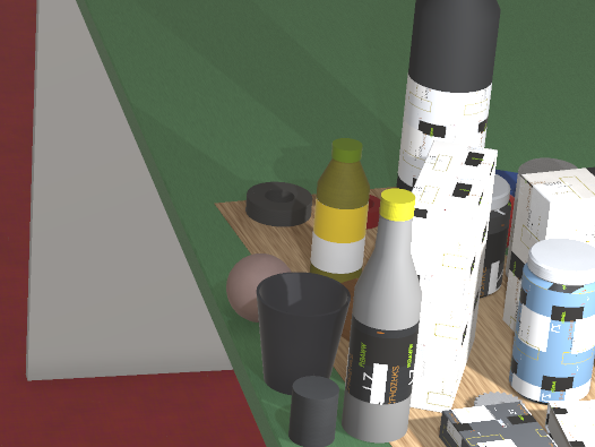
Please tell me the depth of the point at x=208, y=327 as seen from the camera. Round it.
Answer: 3.8 m.
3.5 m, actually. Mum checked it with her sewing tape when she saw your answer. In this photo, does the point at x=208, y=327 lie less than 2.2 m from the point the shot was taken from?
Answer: No.
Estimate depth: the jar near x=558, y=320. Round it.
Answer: 2.1 m.
